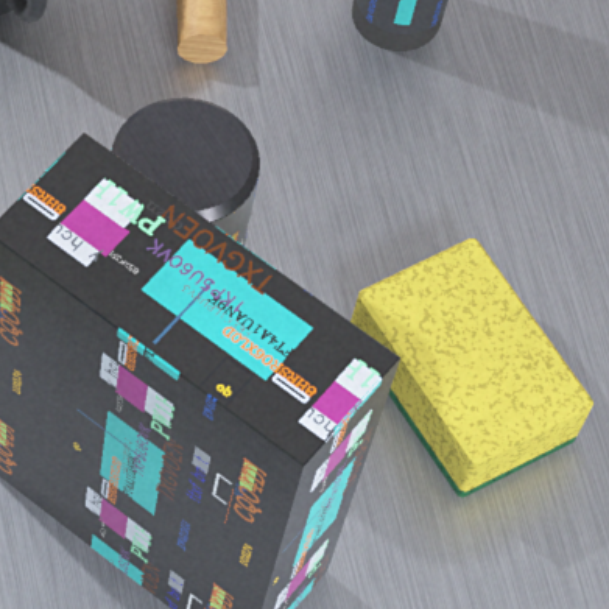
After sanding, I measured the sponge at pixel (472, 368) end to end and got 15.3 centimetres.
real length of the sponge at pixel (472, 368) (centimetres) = 15.3
